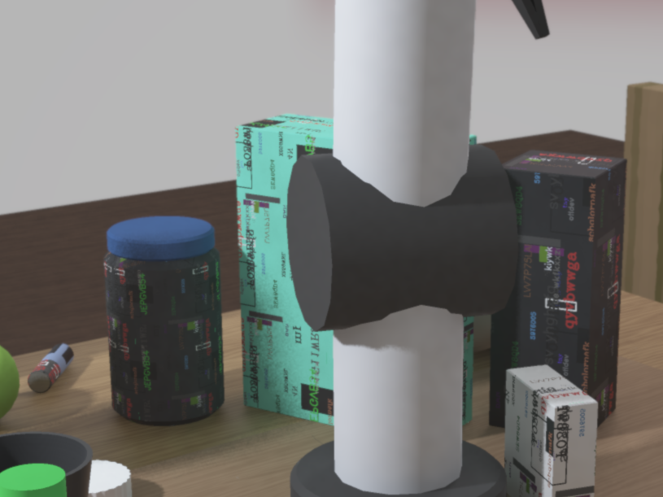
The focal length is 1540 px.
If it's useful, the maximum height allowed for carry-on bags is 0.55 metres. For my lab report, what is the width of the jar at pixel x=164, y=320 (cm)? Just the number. 8
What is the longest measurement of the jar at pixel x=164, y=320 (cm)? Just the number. 15.2
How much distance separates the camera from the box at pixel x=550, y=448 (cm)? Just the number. 92.5
